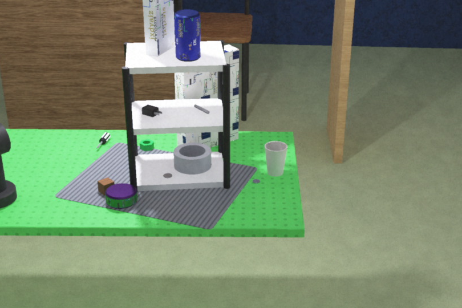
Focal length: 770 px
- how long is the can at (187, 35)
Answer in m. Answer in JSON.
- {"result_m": 0.13}
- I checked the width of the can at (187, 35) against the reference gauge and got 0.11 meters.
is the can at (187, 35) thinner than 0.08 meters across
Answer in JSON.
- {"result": false}
